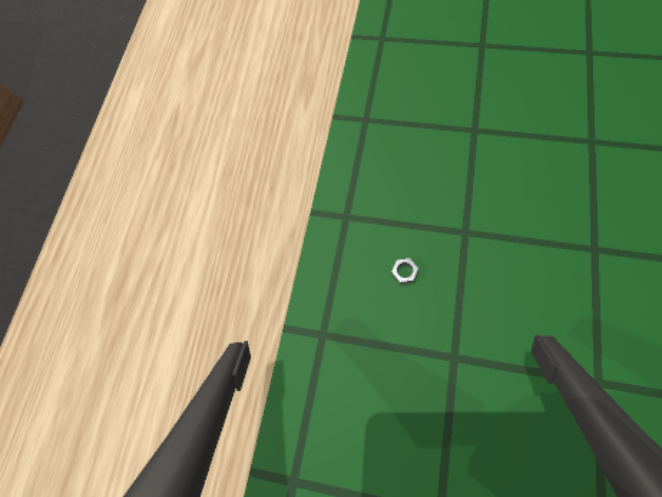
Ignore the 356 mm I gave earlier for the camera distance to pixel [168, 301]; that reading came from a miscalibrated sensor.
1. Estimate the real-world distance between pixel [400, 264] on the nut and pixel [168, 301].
about 104 mm
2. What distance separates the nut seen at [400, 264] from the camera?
about 160 mm
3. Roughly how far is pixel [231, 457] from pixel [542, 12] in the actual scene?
about 263 mm
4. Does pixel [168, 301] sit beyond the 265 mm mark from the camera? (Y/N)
N
